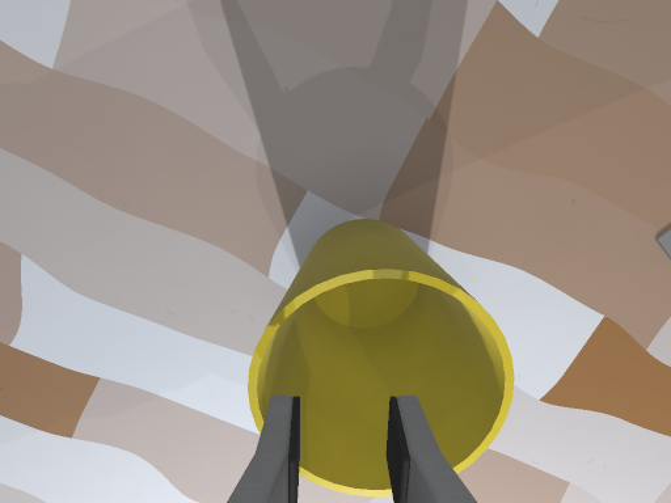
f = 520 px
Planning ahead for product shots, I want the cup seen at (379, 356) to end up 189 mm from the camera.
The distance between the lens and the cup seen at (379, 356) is 248 mm.
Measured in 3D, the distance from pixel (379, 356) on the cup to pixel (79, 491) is 206 mm.
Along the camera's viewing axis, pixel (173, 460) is 303 mm out.
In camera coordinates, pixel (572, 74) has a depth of 232 mm.
